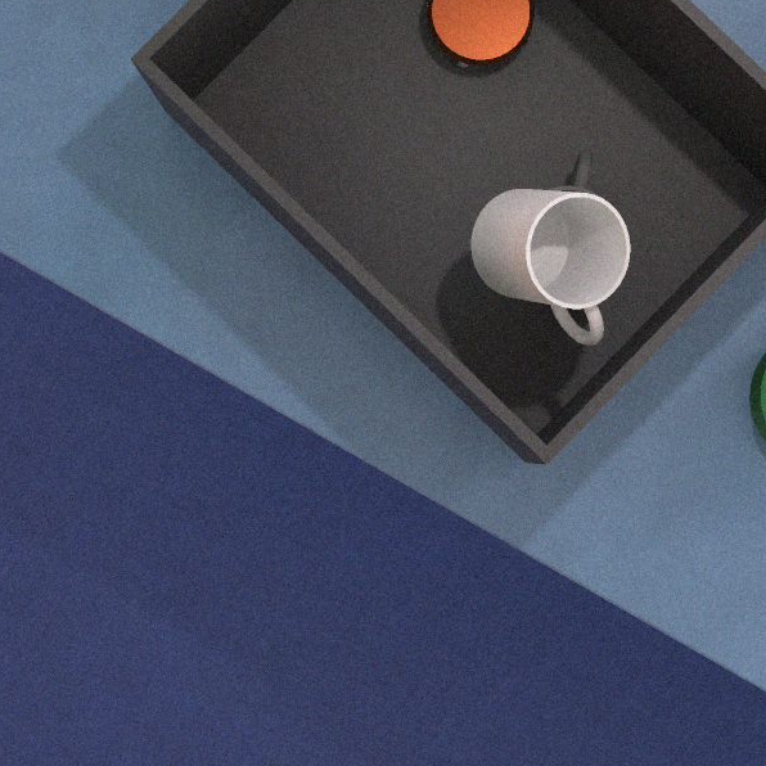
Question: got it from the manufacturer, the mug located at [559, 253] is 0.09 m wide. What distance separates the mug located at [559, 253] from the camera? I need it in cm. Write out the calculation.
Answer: Physical span ≈ 9.0 cm (from the question)
Endpoints: (486, 206), (617, 287)
Span in pixels = √((617 − 486)² + (287 − 206)²) = 154 px
Focal length ≈ 2010 px
Depth = focal length × physical span / span in pixels = 2010 × 9.0 / 154 = 117.5 cm
